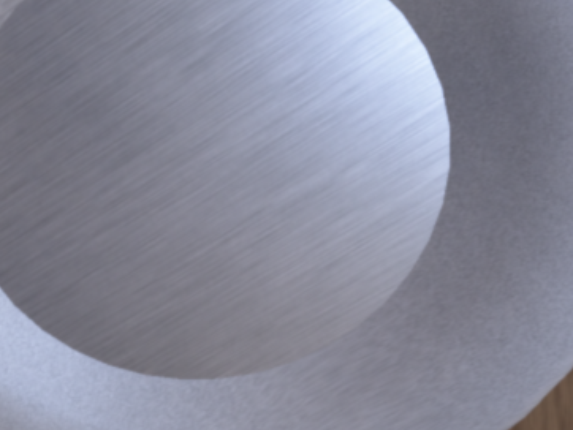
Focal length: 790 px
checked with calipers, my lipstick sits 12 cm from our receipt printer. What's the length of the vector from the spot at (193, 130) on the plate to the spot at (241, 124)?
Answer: approx. 1.2 cm
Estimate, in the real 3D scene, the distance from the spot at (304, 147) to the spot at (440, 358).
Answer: approx. 7.9 cm
